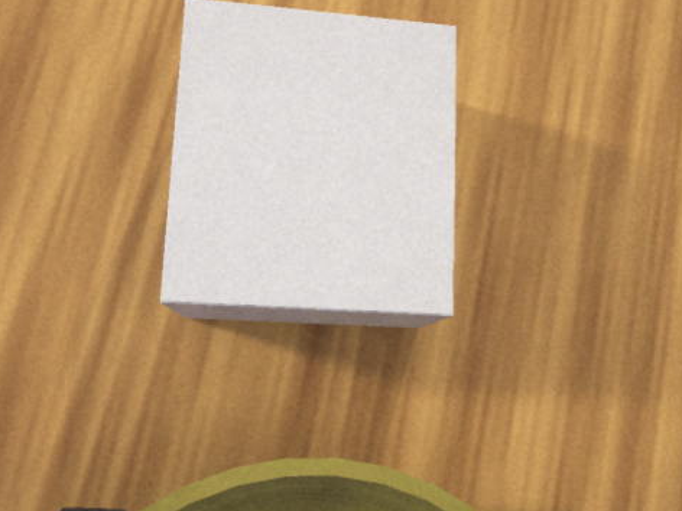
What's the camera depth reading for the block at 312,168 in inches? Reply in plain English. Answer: The distance between the lens and the block at 312,168 is 4.4 inches.
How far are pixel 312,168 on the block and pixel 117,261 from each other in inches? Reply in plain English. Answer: Straight-line distance, pixel 312,168 on the block to pixel 117,261: 2 inches.
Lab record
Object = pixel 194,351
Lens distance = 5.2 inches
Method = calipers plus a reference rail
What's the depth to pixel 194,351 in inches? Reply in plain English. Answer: Relative to the camera, pixel 194,351 sits at a depth of 5.2 inches.
